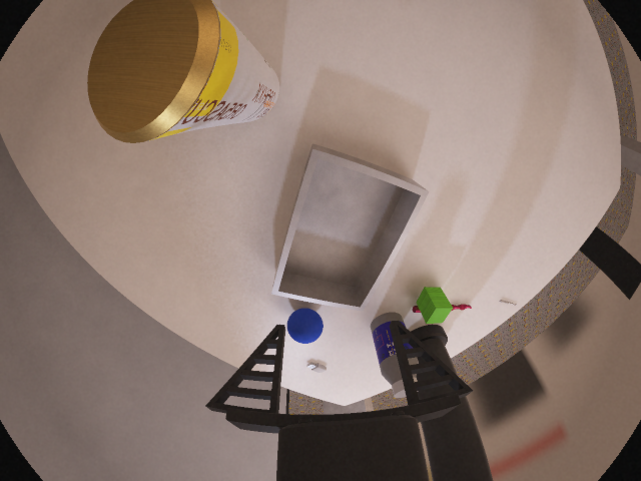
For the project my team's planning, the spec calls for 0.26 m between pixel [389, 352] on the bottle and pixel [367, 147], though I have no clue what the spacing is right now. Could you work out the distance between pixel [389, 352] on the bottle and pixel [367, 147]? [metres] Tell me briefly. Roughly 0.218 m.
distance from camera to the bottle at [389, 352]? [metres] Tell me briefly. Close to 0.234 m.
